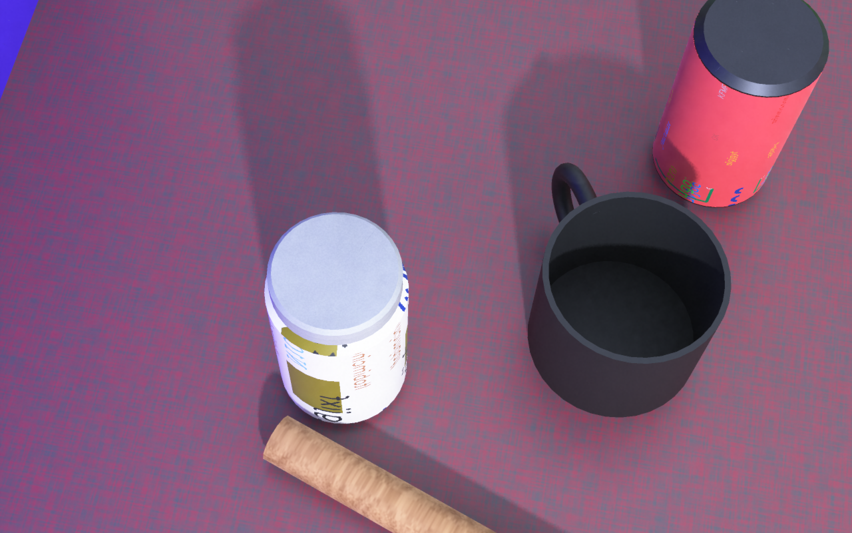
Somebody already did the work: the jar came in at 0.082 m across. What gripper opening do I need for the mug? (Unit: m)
0.117 m.
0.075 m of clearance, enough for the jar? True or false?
False.
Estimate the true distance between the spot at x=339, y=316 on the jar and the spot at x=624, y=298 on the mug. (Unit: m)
0.258 m.
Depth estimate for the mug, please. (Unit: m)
0.936 m.
